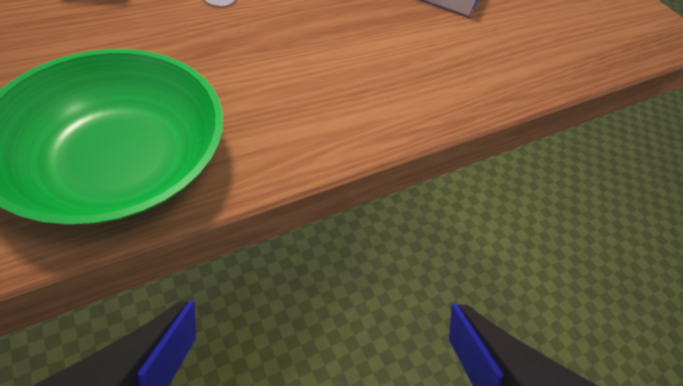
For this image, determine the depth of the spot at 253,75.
approximately 227 mm
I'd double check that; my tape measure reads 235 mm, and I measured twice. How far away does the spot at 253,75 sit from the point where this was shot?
235 mm
